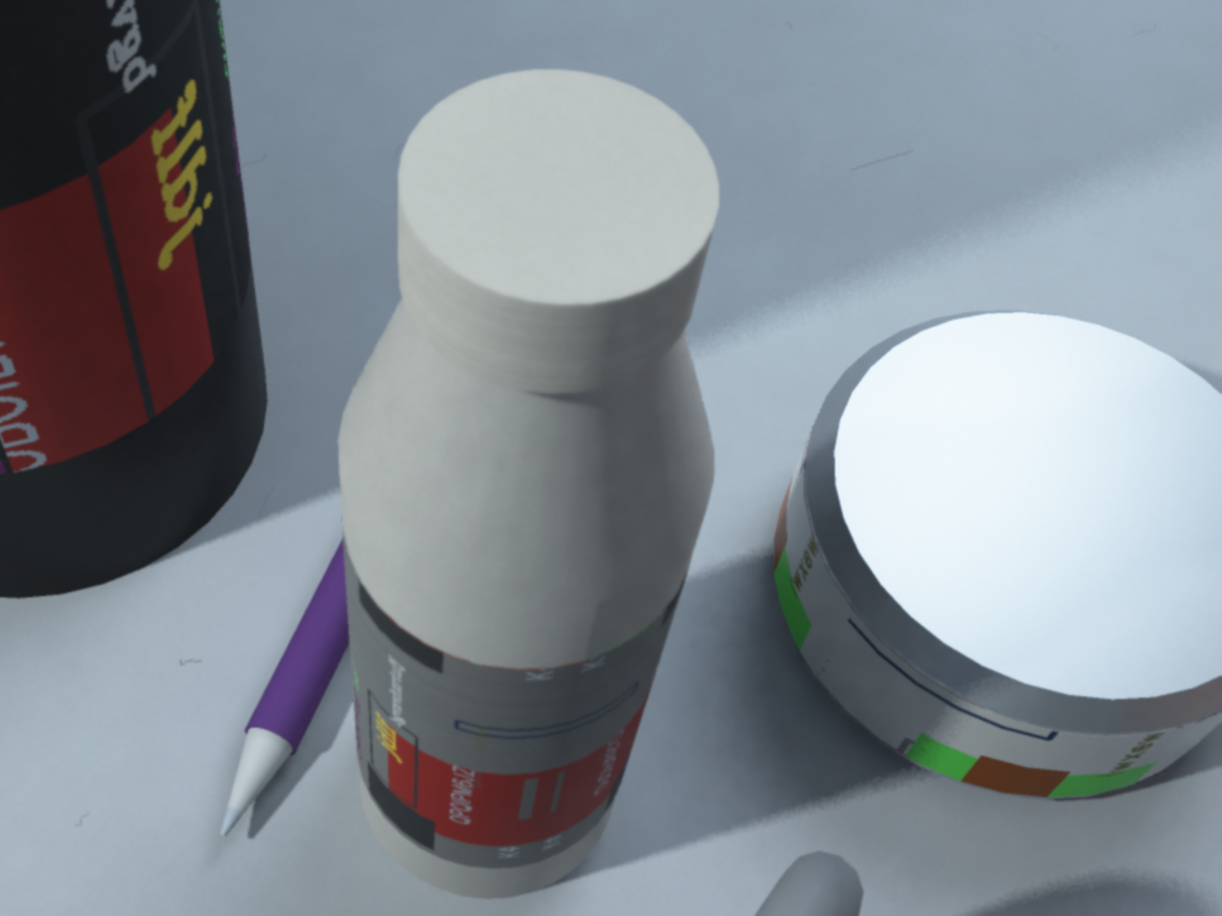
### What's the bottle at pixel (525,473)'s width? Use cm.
~4.2 centimetres.

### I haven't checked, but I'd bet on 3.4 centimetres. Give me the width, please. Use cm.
~4.2 centimetres.

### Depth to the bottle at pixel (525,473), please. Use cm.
~15.5 centimetres.

